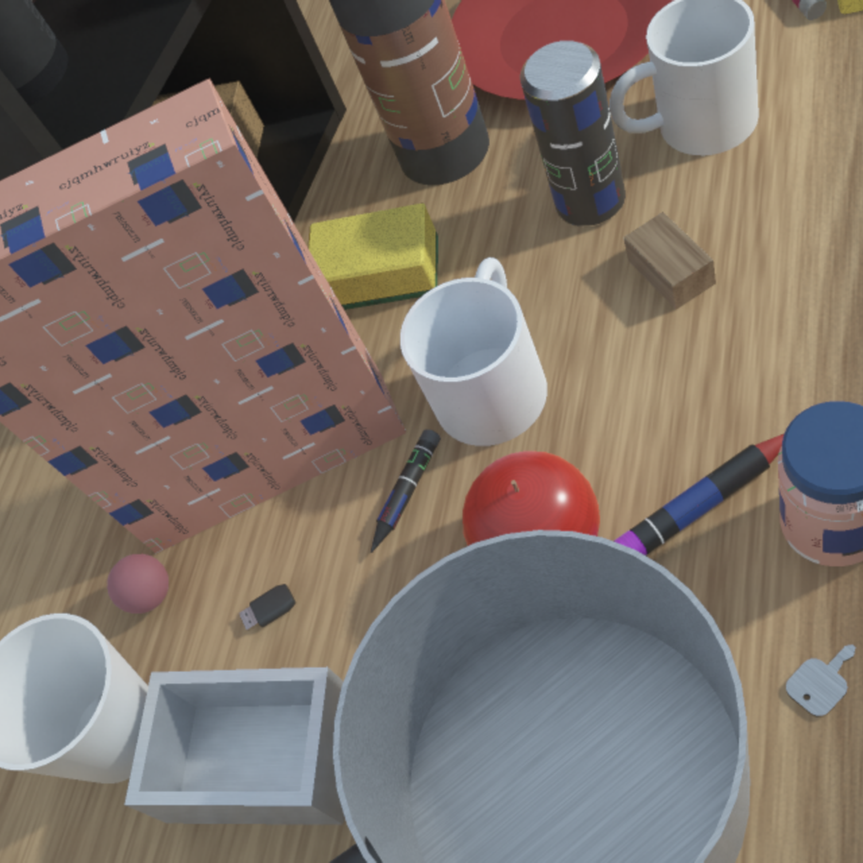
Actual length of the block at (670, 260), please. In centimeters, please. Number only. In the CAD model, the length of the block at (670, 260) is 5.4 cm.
5.4

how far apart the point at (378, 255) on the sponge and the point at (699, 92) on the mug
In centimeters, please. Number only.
21.6

